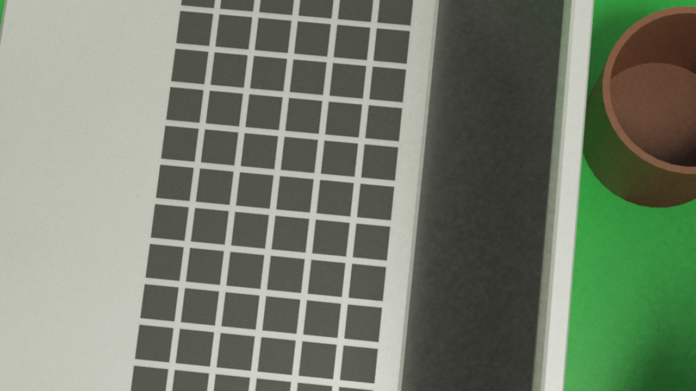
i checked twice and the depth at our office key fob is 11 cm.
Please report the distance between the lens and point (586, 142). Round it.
67 cm
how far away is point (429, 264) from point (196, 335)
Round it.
12 cm
